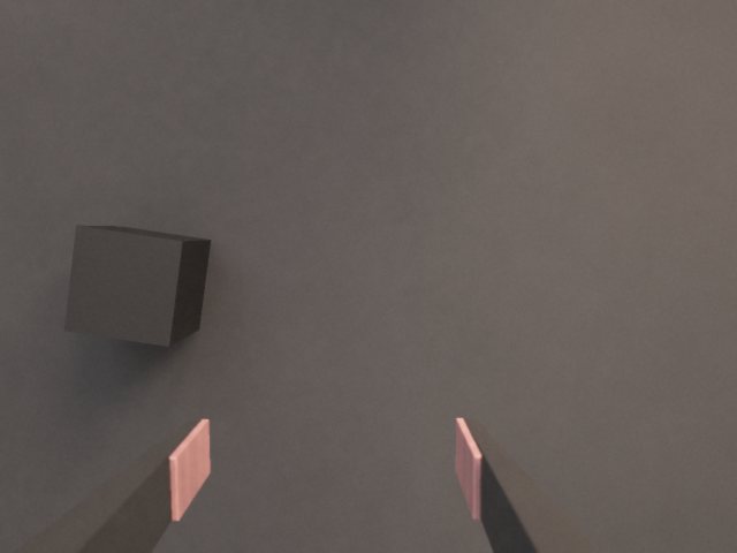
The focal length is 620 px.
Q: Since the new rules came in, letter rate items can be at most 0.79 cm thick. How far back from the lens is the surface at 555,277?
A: Roughly 26.8 cm.
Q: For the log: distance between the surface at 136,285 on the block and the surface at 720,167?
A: Roughly 24.3 cm.
